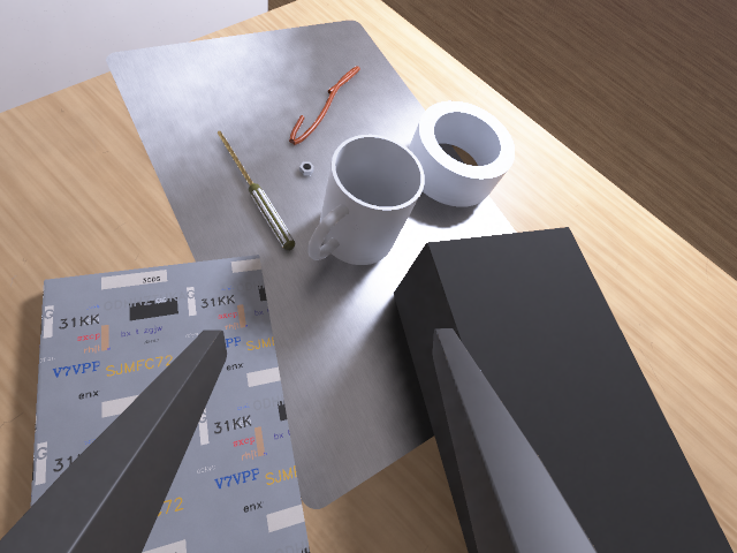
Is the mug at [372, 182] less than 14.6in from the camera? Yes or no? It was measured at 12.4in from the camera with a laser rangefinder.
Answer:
Yes
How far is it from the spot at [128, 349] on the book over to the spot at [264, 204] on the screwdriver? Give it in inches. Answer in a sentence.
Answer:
I get 5.2in.
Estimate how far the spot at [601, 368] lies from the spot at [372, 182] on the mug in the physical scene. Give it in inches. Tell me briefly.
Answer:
Straight line: 7.7in.
